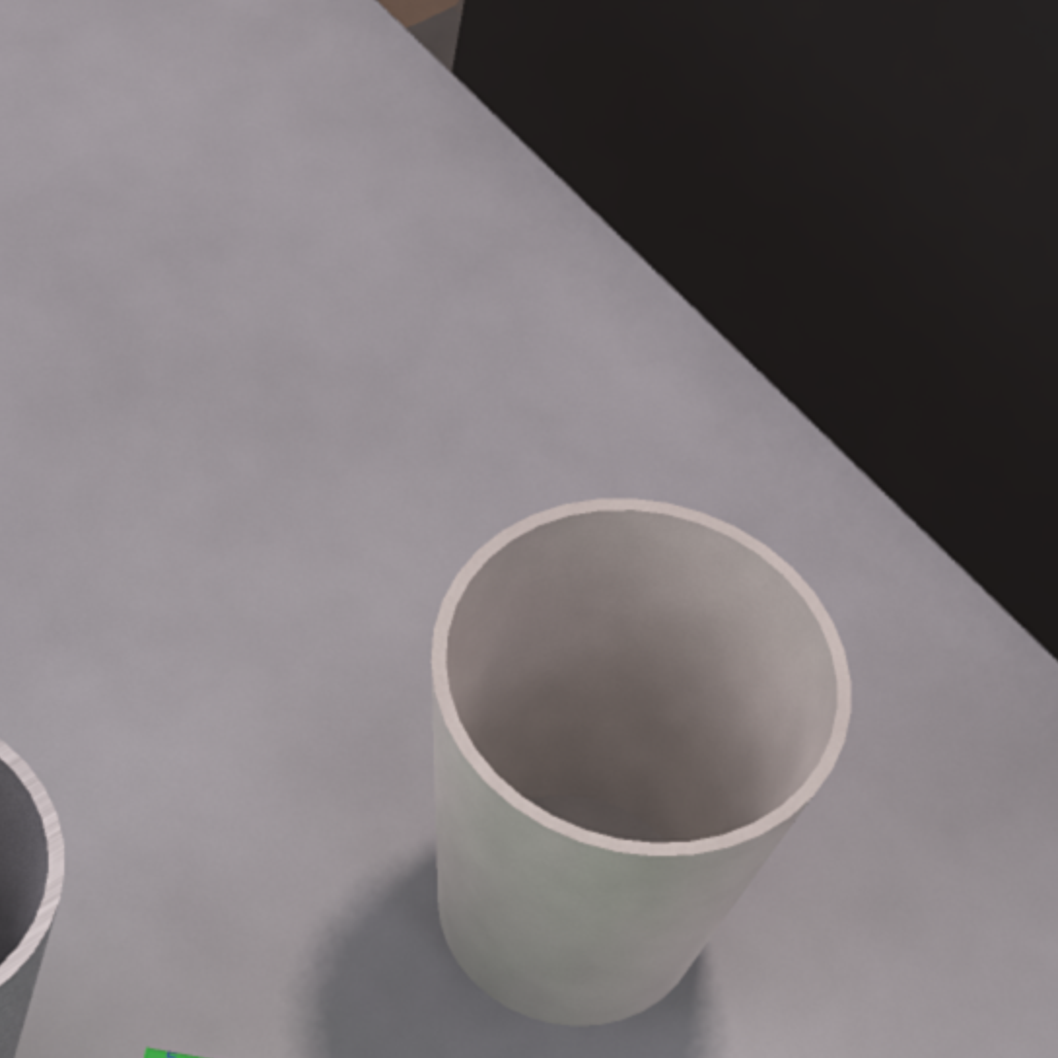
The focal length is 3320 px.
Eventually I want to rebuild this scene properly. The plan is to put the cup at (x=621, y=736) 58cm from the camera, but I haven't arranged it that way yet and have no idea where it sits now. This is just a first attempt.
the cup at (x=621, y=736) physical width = 8.4cm
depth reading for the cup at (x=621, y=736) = 77.1cm
